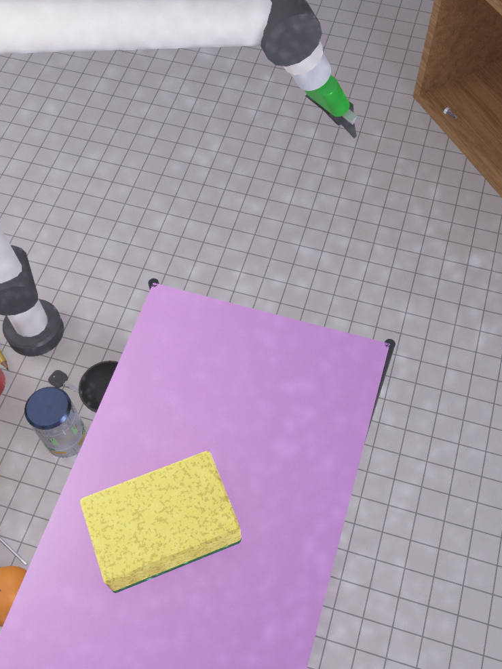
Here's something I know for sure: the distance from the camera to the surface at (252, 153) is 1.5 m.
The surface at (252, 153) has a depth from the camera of 1.5 m.
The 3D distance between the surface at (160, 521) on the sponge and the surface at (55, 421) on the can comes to 0.61 m.
